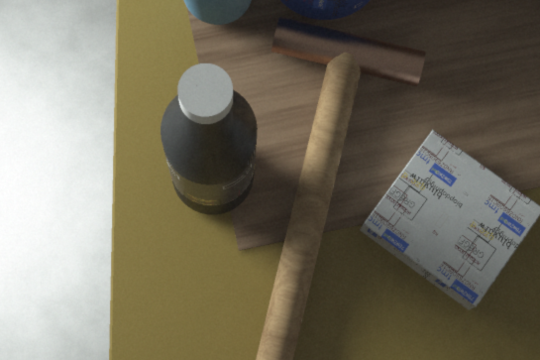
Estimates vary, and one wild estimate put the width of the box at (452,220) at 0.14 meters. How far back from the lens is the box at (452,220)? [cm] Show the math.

Real size ≈ 9.5 cm
Endpoints: (396, 179), (508, 260)
Size in the image = √((508 - 396)² + (260 - 179)²) = 138 px
Focal length ≈ 1190 px
Depth = focal length × real size / size in the image = 1190 × 9.5 / 138 = 81.9 cm
